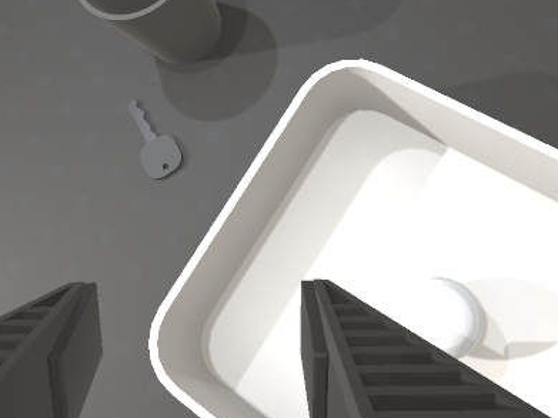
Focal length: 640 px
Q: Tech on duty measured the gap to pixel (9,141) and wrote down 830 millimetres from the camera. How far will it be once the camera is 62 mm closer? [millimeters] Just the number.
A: 768
